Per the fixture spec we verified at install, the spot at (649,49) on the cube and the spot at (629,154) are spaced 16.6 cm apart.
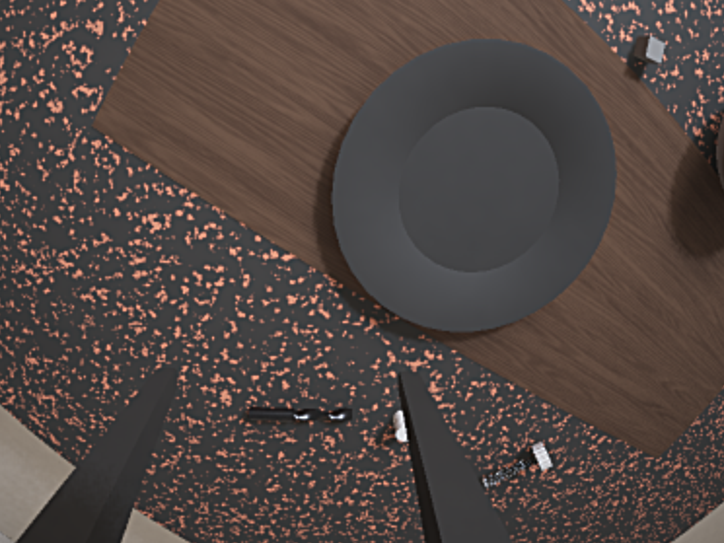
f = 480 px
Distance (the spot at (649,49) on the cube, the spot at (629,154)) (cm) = 16.6
